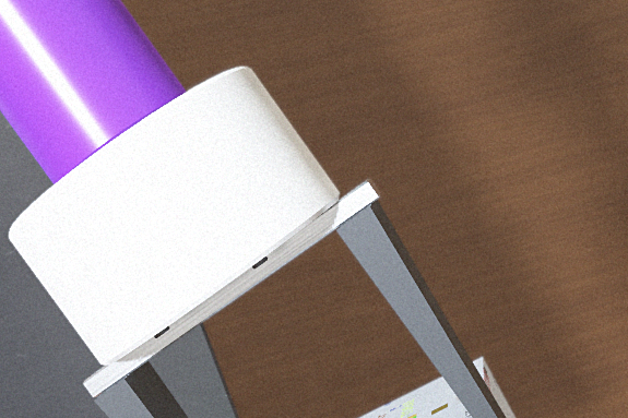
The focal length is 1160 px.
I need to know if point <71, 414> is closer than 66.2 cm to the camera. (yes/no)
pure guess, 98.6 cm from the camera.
yes
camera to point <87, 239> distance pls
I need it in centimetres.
roughly 30 cm
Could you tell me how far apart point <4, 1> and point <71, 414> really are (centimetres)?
roughly 24.5 cm
